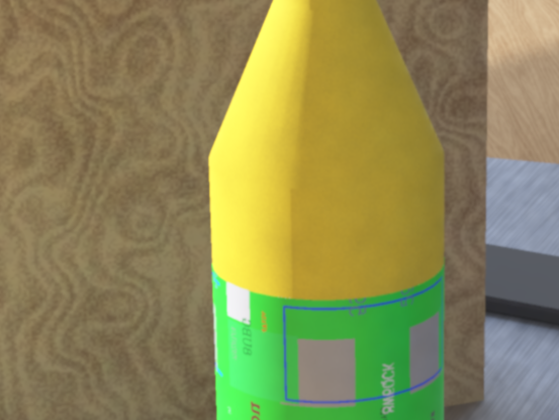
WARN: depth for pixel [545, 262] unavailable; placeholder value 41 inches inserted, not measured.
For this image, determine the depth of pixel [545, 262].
45.6 inches
